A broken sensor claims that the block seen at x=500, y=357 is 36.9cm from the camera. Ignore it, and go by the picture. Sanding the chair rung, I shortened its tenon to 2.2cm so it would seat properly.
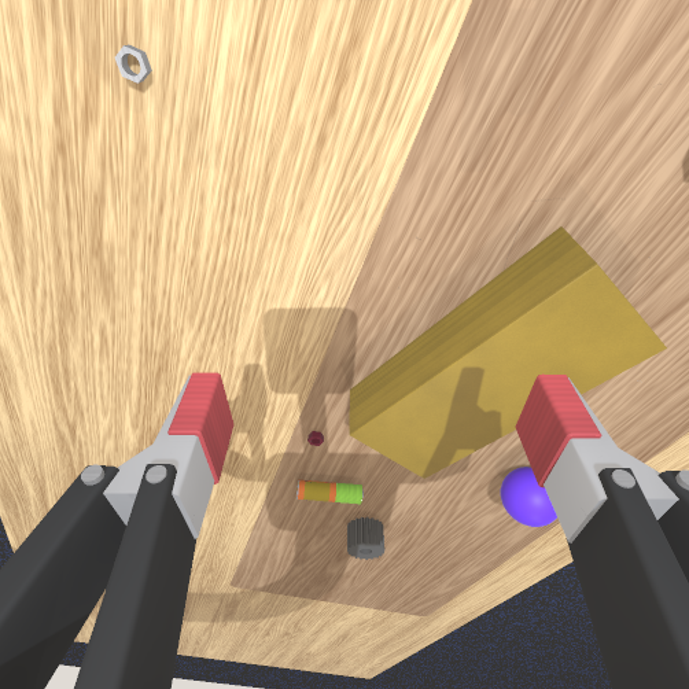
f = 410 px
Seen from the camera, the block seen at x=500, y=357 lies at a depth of 18.7cm.
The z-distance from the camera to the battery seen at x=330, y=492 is 30.8cm.
